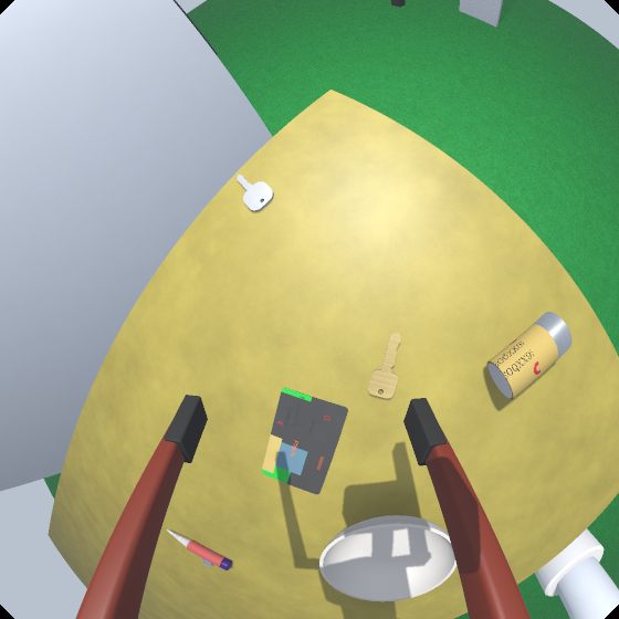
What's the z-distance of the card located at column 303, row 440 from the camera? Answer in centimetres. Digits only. 19.3
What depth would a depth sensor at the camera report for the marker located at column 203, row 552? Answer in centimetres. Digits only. 20.2
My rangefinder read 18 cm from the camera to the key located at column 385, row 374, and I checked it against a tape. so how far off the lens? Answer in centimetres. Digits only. 18
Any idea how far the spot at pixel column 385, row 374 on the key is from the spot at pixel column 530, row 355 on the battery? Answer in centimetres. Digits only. 10.3
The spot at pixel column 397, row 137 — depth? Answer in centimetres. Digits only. 19.1
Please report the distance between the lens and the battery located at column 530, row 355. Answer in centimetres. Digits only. 12.8
